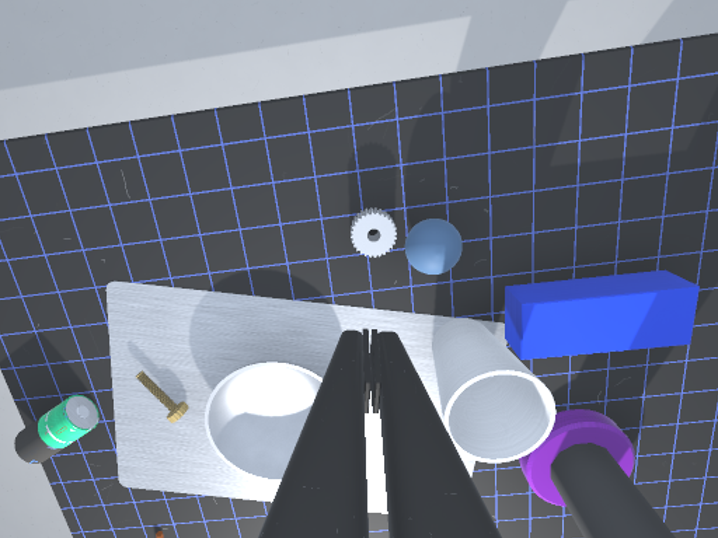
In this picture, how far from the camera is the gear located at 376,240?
338 mm
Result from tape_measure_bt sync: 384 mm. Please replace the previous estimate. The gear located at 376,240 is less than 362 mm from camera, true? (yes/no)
no
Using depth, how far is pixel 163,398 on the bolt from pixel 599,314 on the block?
389 mm
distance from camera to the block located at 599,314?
384 mm
